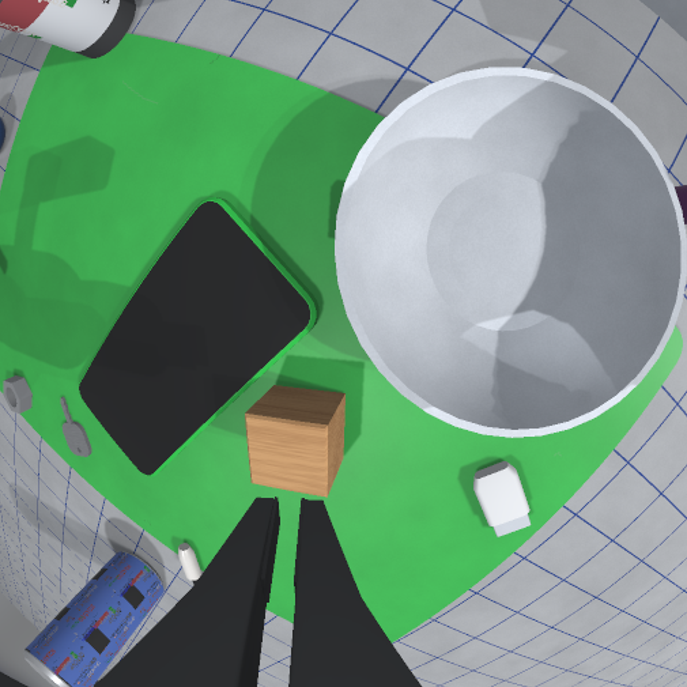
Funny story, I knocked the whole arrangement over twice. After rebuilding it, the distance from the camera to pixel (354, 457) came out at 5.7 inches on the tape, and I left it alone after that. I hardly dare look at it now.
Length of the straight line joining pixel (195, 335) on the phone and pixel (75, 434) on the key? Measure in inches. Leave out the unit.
4.7
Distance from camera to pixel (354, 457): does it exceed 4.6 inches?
yes
